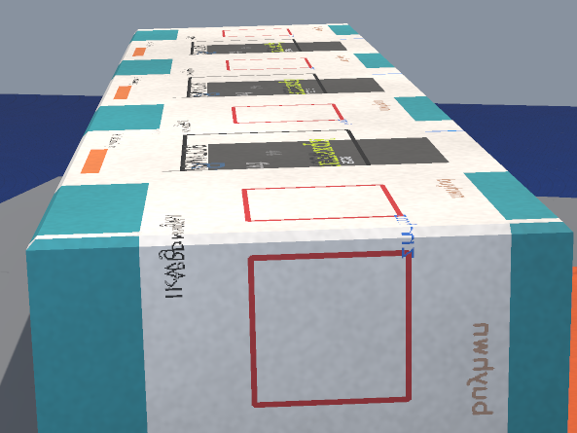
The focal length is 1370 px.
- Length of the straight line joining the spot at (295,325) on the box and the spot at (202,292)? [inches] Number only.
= 0.3
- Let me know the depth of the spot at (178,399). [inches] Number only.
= 4.8
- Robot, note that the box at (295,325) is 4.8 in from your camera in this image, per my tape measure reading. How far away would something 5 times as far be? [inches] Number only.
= 24
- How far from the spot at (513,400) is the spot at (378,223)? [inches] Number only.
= 0.8
